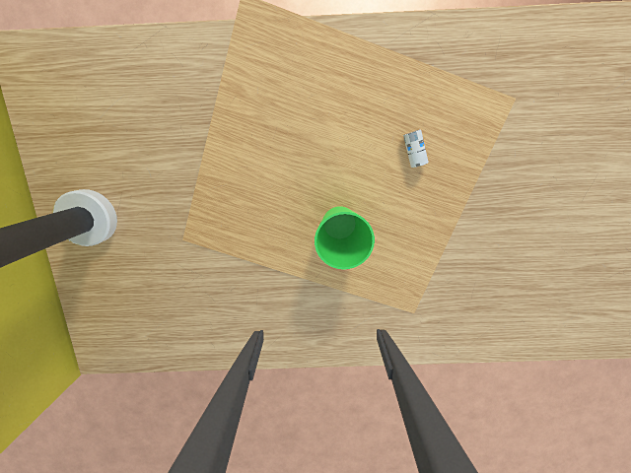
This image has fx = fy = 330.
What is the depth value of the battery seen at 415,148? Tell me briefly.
Along the camera's viewing axis, the battery seen at 415,148 is 480 mm out.
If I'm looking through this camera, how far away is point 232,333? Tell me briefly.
Measured from the camera, point 232,333 is 598 mm away.
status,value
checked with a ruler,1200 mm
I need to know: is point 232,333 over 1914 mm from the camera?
no
